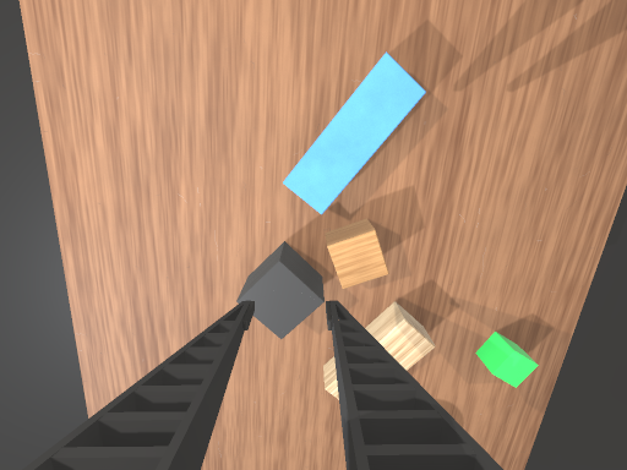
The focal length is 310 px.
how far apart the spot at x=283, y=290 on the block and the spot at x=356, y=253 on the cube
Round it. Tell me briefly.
It comes to 7 cm.
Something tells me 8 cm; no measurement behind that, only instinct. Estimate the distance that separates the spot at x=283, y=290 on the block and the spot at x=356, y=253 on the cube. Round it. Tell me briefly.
Roughly 7 cm.
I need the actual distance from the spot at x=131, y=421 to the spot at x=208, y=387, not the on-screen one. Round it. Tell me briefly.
Around 2 cm.
